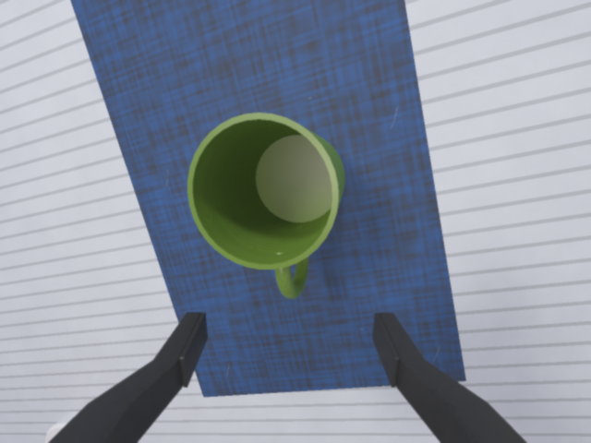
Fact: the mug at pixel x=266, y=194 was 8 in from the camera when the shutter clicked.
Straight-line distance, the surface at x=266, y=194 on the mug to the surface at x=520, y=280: 7 in.
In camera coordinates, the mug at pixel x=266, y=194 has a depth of 8 in.
